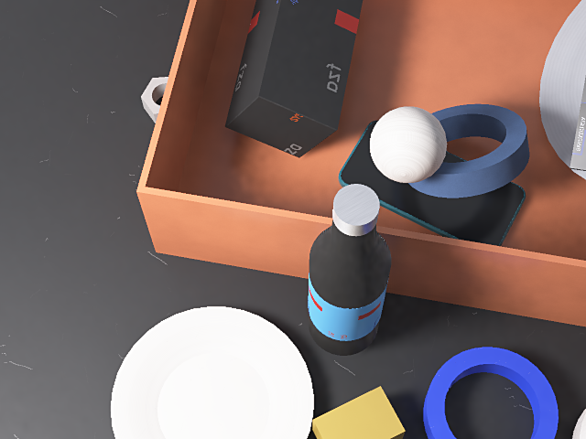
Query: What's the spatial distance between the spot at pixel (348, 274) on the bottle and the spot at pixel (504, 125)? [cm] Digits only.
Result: 24.6
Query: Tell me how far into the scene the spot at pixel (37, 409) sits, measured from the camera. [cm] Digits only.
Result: 86.1
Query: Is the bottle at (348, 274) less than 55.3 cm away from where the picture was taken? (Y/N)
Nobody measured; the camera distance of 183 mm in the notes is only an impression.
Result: N.
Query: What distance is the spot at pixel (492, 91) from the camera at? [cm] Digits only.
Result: 98.2
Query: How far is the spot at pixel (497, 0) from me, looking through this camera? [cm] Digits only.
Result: 102.5
